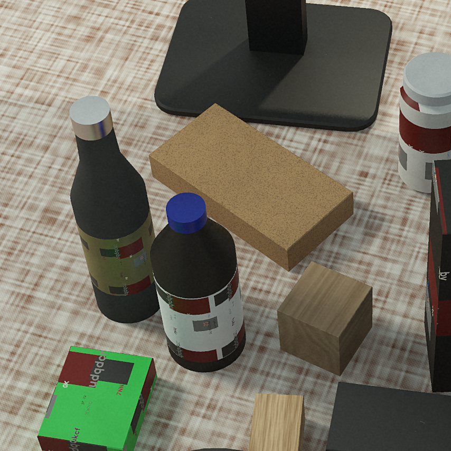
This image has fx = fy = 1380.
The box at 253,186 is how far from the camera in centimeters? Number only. 123.7
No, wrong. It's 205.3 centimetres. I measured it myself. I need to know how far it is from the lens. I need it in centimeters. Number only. 205.3
